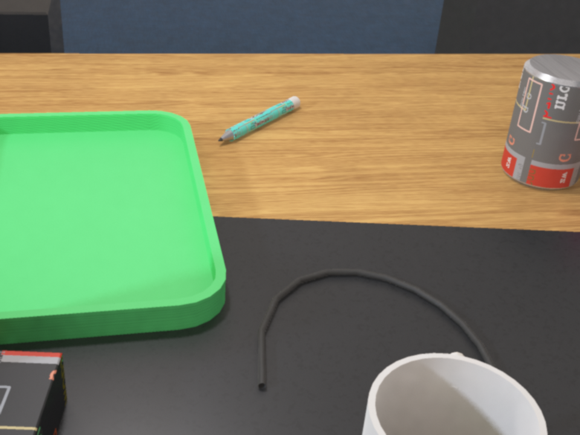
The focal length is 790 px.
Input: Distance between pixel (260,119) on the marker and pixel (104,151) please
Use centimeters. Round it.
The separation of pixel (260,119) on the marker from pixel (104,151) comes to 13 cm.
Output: 13
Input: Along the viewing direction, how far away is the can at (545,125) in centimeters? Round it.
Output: 56
